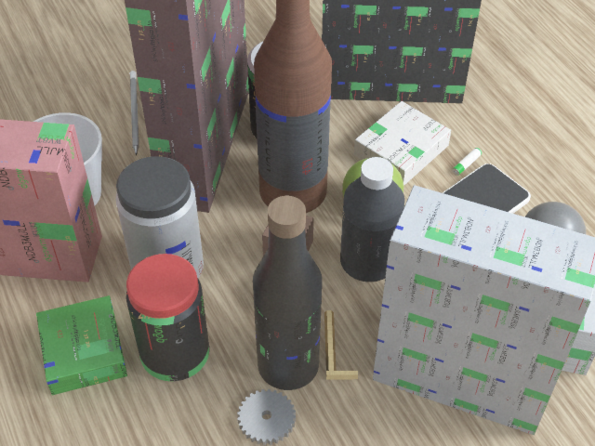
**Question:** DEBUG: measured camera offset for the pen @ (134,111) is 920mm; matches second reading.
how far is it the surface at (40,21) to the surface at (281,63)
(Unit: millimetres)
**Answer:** 405mm

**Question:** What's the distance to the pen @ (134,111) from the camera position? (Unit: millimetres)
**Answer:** 920mm

